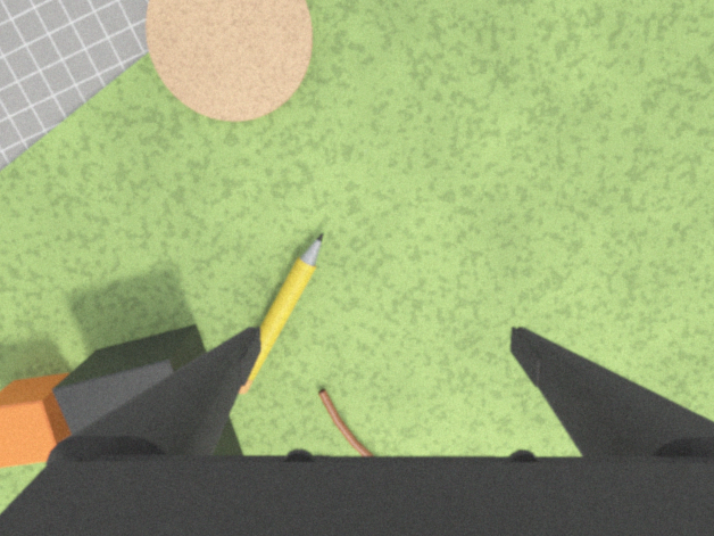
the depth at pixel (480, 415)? That's 13.5 inches.
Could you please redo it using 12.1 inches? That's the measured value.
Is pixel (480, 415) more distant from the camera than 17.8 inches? No.
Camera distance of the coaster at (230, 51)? It's 10 inches away.
